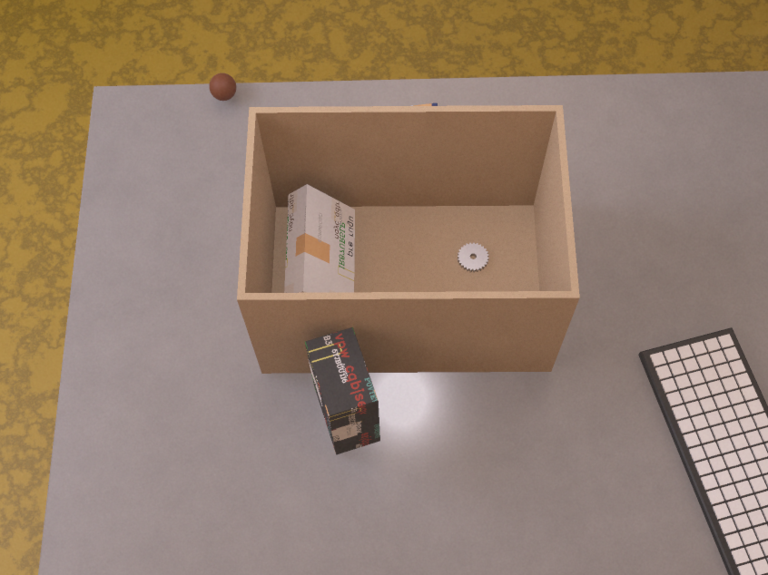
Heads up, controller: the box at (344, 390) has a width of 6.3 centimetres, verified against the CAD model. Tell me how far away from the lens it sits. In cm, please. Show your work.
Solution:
True size: about 6.3 cm (as stated)
Endpoints: (319, 398), (371, 381)
Apparent size = sqrt((371 - 319)^2 + (398 - 381)^2) = 55 px
Focal length: about 990 px
Distance from the camera = focal length * true size / apparent size = 990 * 6.3 / 55 = 113.4 cm
